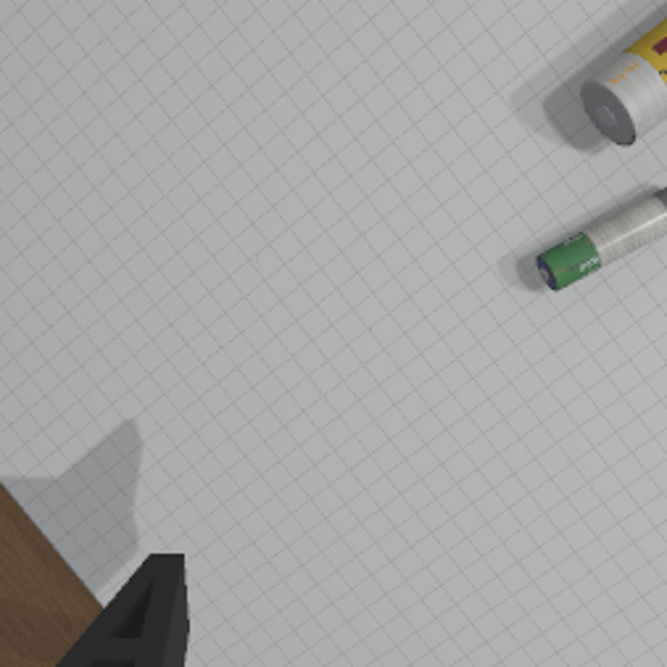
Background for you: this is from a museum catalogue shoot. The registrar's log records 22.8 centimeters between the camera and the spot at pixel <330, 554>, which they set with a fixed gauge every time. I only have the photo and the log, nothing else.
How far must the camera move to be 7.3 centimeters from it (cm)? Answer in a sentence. Going by the figure you gave, it's 15.5 centimeters.
